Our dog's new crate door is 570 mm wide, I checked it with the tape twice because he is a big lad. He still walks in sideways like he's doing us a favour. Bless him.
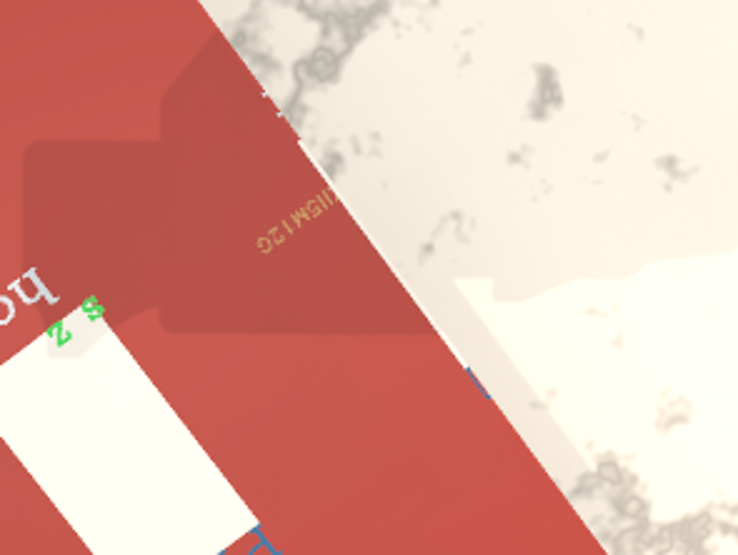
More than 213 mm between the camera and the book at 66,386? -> yes
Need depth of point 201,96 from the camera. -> 253 mm from the camera.
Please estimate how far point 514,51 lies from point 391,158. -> Approximately 35 mm.
